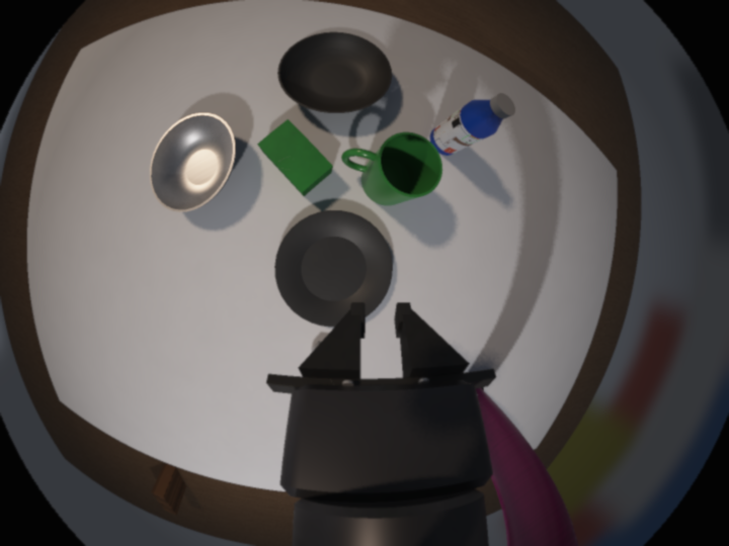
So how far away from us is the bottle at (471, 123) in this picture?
about 9.5 inches
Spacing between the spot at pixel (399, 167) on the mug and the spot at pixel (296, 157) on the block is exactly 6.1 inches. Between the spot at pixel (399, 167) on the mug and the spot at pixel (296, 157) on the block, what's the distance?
6.1 inches
